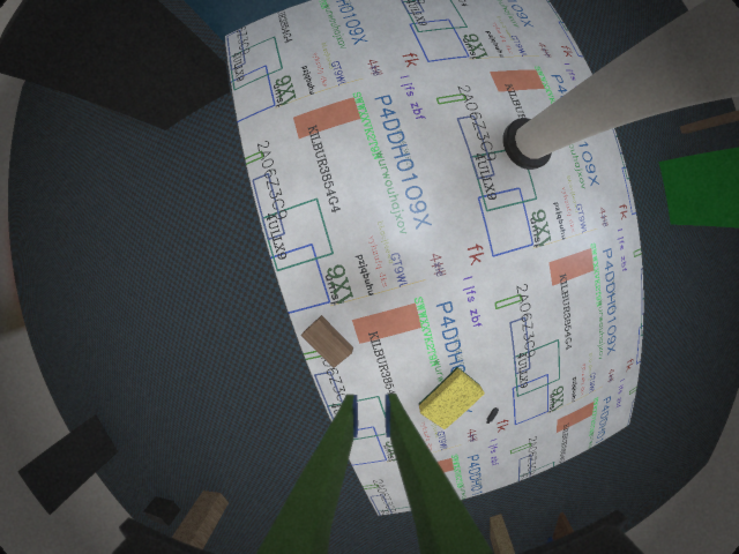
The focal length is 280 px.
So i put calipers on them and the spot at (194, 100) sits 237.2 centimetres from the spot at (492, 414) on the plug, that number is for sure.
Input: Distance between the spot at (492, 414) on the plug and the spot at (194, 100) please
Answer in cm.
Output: 237.2
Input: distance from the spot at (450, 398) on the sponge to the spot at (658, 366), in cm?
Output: 299.2
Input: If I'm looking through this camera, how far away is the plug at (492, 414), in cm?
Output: 63.7
